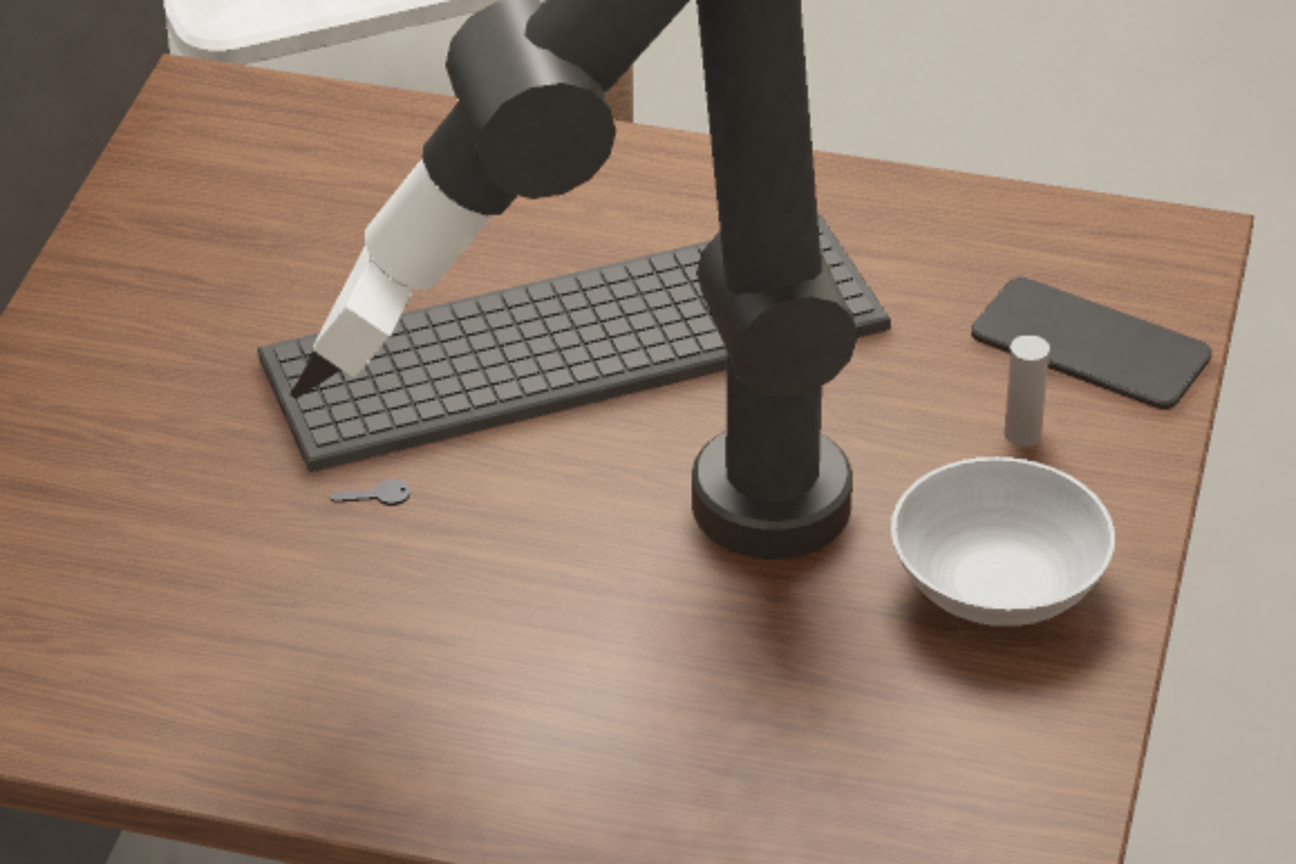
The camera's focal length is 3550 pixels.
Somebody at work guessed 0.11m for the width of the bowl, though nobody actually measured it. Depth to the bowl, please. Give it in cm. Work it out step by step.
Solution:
Physical span ≈ 14.3 cm
Endpoints: (894, 541), (1113, 541)
Span in the image = 1113 - 894 = 219 px
Depth = focal length * physical span / span in the image = 3550 * 14.3 / 219 = 231.8 cm
